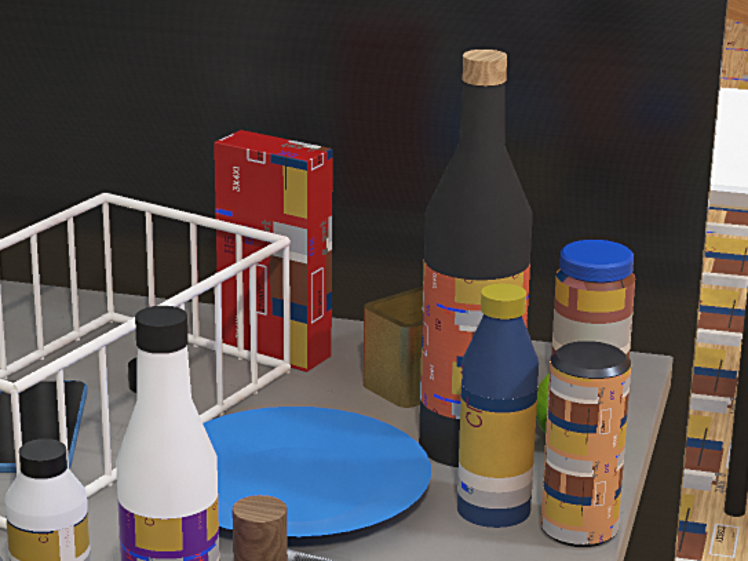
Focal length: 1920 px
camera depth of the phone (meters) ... 1.472
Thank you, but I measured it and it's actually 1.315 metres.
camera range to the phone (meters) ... 1.315
